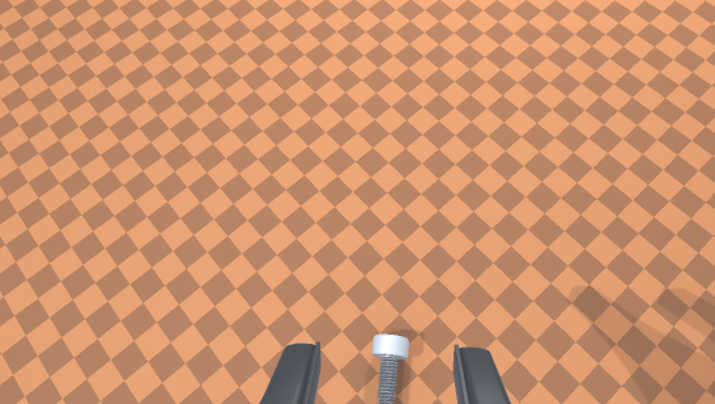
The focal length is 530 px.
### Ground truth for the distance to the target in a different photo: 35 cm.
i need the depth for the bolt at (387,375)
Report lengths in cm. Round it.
22

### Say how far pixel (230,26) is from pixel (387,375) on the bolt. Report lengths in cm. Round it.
22

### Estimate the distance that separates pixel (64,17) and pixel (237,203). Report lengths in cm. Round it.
17

